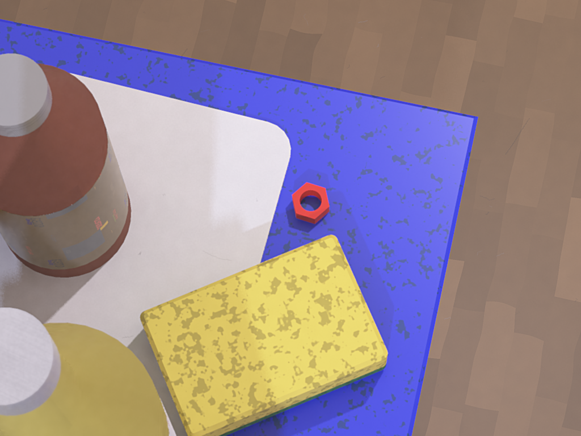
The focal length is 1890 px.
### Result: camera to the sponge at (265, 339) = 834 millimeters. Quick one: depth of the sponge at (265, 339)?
834 millimeters

